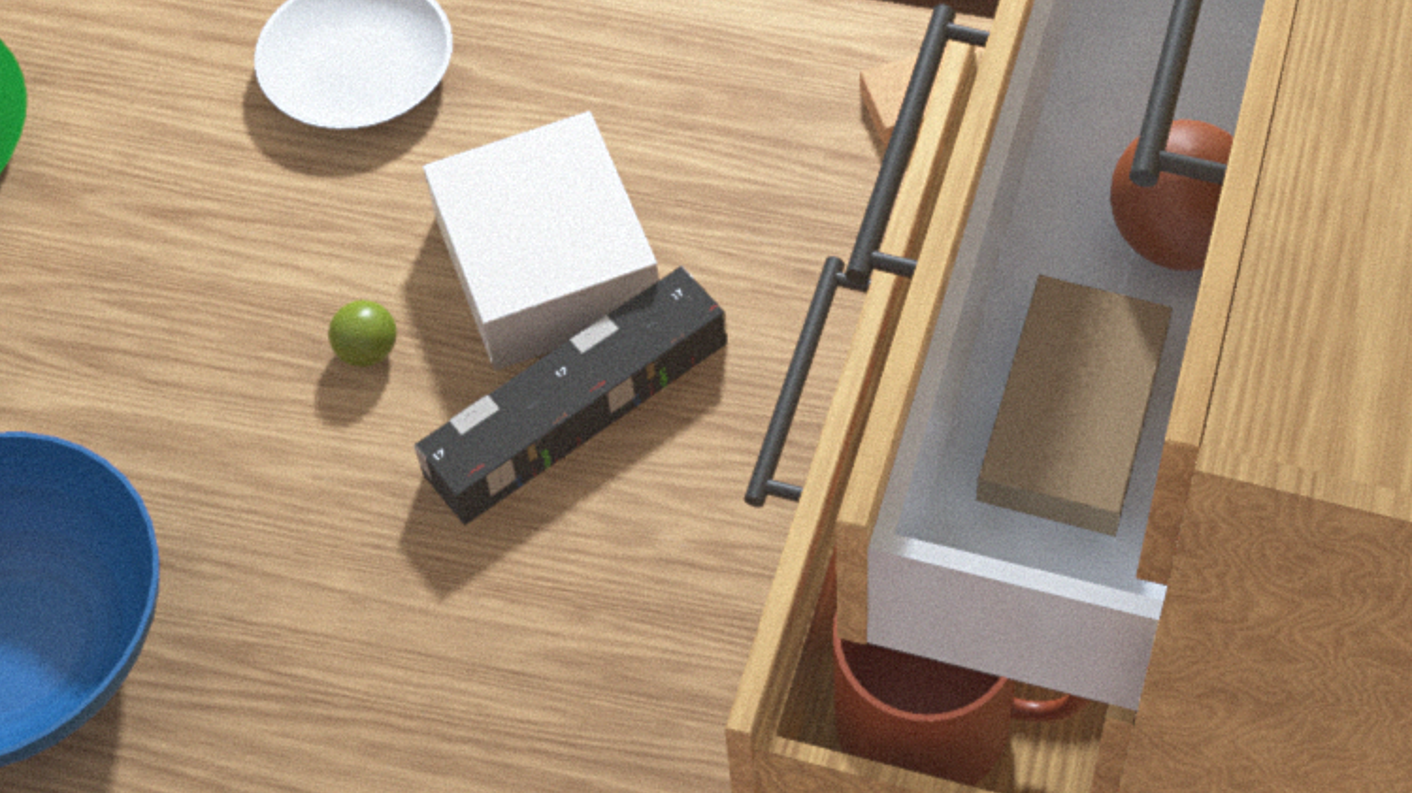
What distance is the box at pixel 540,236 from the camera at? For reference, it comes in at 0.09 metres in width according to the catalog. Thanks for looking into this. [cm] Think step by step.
Real size = 9.0 cm (from the question)
Edge pixels: (457, 269), (630, 204)
Size in the image = sqrt((630 - 457)^2 + (269 - 204)^2) = 185 px
Focal length: about 2420 px
Depth = focal length * real size / size in the image = 2420 * 9.0 / 185 = 117.7 cm
